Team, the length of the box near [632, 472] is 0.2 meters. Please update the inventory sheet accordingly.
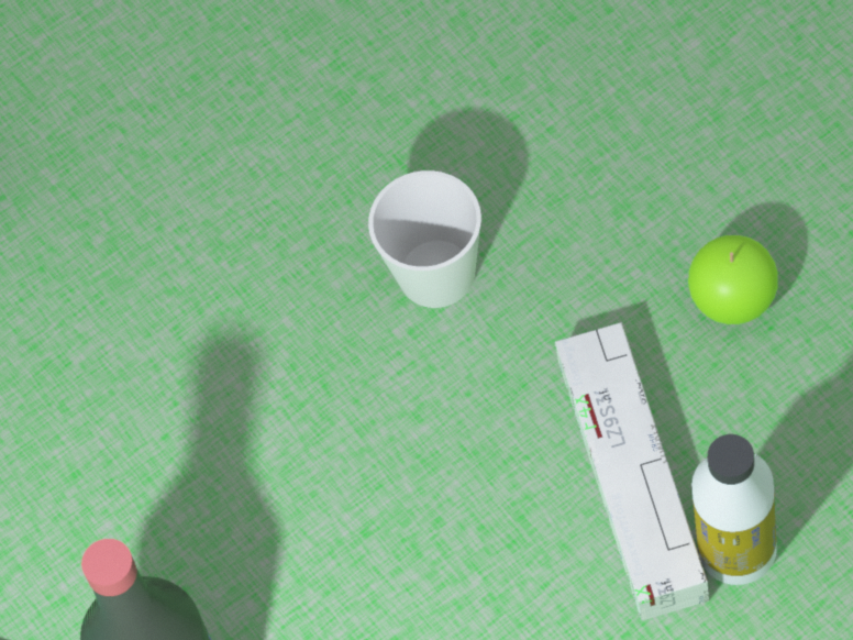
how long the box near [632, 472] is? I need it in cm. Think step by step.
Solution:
Real span = 20.0 cm (your figure)
There's nothing to calculate: the length is 20.0 cm.
